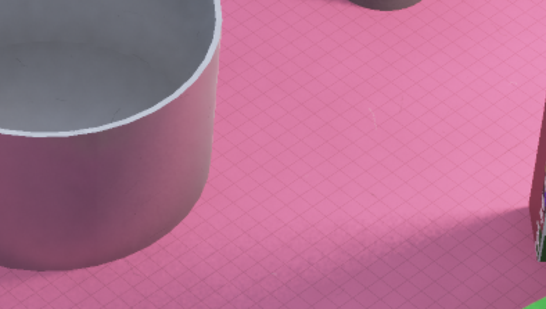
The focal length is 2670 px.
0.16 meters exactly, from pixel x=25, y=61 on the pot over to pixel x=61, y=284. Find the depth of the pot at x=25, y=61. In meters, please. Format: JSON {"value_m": 1.44}
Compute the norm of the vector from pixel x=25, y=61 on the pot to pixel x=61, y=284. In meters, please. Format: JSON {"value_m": 0.16}
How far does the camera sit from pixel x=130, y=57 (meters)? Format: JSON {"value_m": 1.45}
